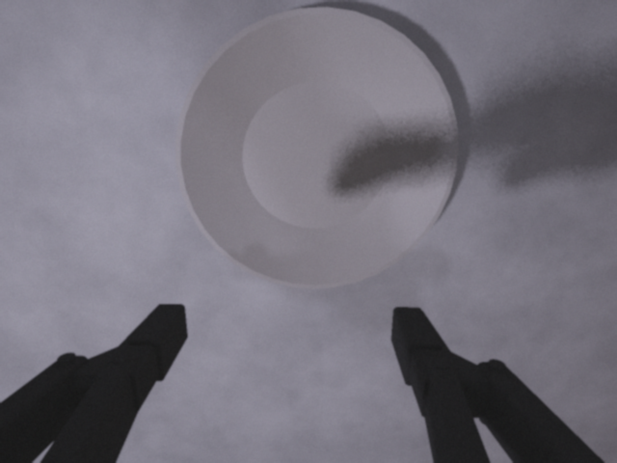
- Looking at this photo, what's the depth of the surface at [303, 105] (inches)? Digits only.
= 9.4
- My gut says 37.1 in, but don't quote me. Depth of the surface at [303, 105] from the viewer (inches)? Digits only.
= 9.4
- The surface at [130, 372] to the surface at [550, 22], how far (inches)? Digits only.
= 11
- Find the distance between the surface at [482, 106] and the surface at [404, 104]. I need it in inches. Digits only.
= 2.1
